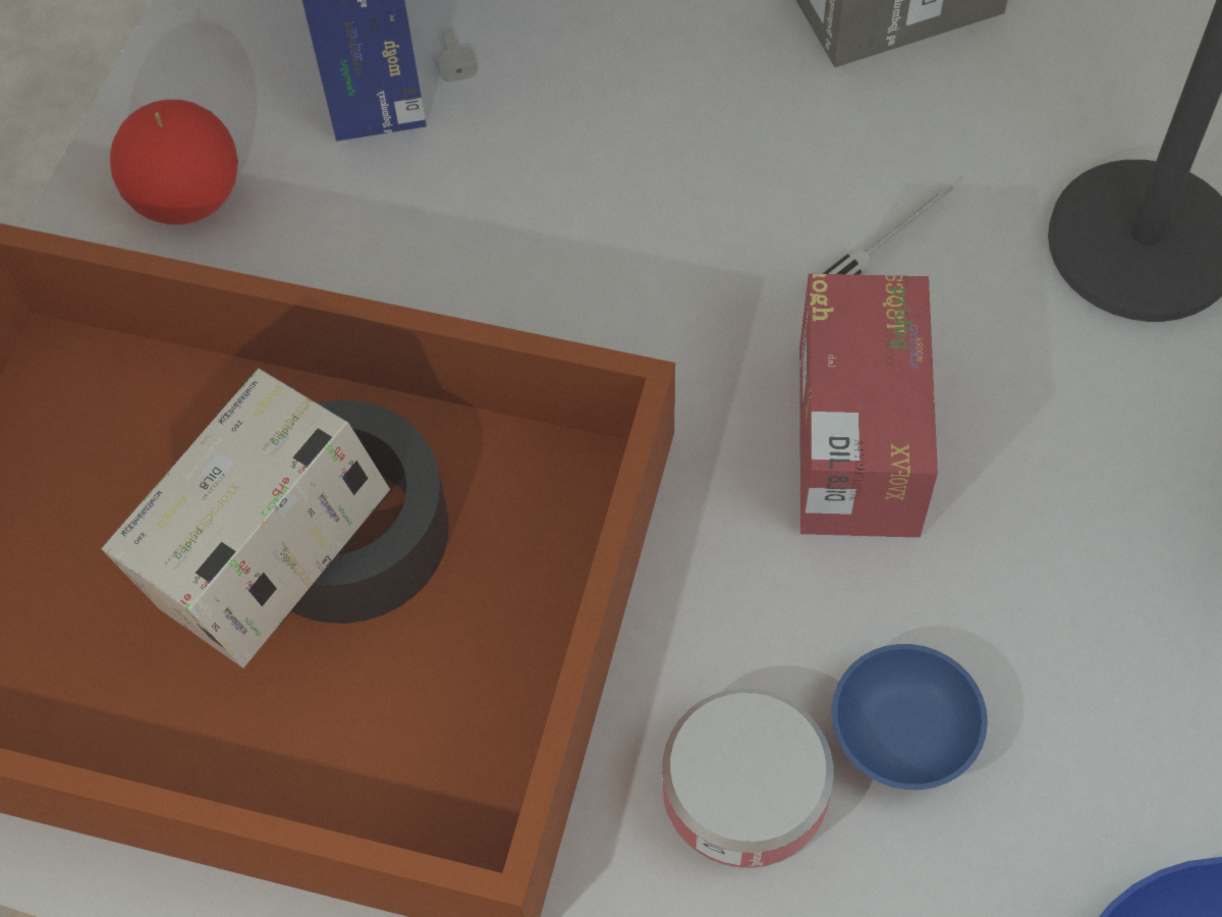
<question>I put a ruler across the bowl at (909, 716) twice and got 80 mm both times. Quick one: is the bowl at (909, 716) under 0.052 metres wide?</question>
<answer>Nope.</answer>
